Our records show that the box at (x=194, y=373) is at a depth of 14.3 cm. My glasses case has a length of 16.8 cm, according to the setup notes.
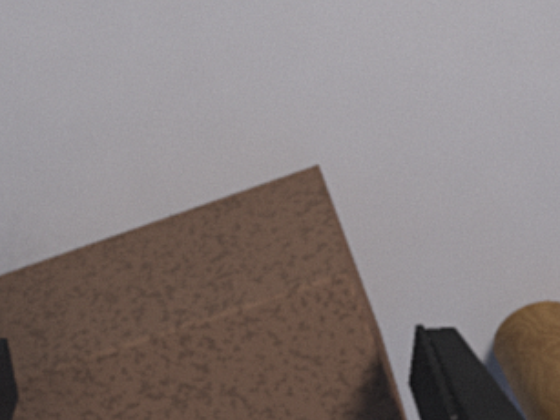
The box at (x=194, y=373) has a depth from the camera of 14.3 cm.
